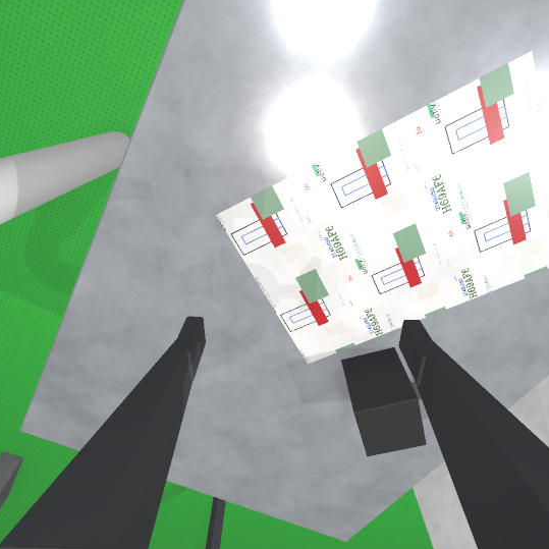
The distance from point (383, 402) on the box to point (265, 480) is 280 millimeters.
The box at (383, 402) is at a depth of 358 millimeters.
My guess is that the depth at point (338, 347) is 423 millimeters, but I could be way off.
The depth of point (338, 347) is 422 millimeters.
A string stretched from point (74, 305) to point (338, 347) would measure 301 millimeters.
